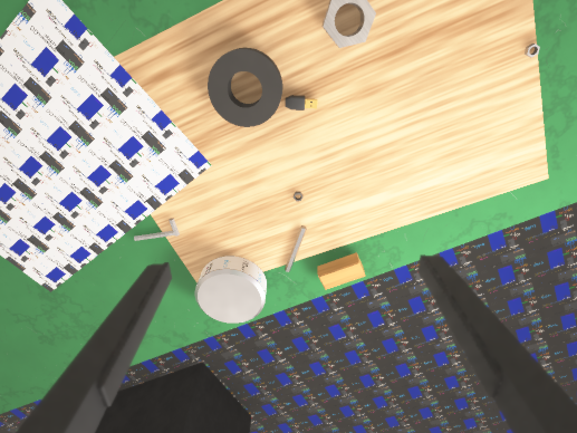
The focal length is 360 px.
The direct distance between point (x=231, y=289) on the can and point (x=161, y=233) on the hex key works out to 10.6 cm.
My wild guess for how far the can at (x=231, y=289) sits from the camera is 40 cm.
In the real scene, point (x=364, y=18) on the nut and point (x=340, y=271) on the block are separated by 26.1 cm, point to point.
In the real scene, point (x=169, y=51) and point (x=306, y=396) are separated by 185.3 cm, point to point.
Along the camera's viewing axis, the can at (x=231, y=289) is 42.2 cm out.
